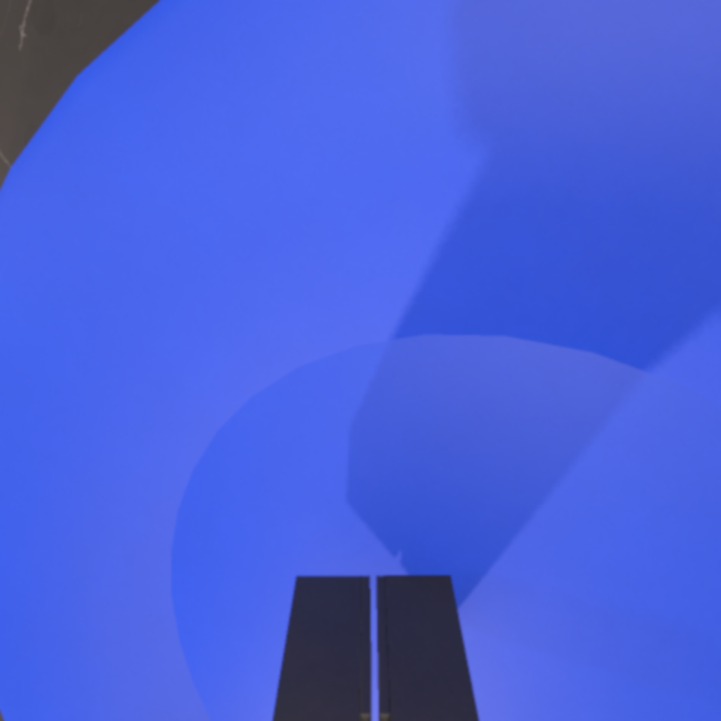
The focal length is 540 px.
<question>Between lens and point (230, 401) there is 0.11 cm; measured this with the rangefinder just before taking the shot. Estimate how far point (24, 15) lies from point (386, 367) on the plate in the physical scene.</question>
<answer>About 0.11 m.</answer>
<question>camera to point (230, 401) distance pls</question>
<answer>It looks closer to 0.11 m, so I'd double-check that 0.11 cm.</answer>
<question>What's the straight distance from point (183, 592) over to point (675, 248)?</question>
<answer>About 0.13 m.</answer>
